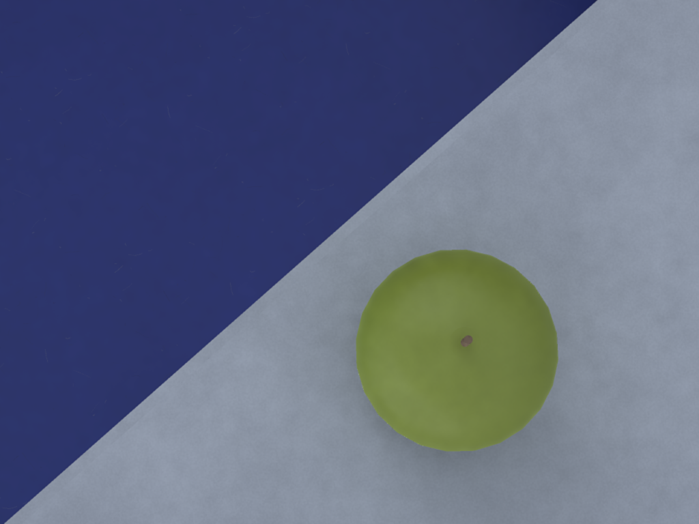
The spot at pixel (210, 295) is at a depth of 102.5 cm.
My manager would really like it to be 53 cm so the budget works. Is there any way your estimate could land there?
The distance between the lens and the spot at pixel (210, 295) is 102.5 cm.
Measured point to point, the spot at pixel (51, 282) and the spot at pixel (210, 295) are 13.9 cm apart.
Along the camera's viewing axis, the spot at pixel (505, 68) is 105.6 cm out.
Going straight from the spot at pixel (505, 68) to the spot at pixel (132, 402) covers 44.1 cm.
